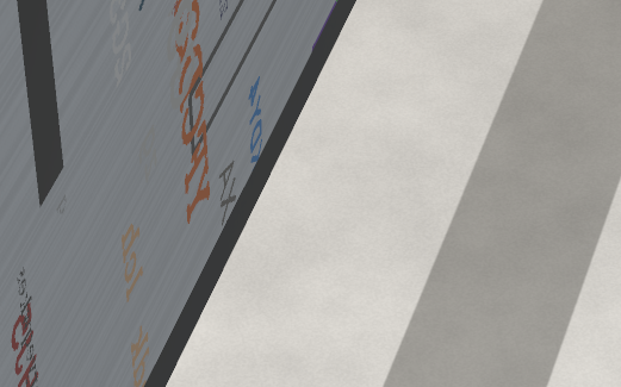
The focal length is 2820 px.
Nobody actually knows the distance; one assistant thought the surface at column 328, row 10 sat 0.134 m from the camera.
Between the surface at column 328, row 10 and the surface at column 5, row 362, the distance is 0.165 m.
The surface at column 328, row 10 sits 0.57 m from the camera.
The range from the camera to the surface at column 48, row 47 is 0.415 m.
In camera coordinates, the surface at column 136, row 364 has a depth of 0.491 m.
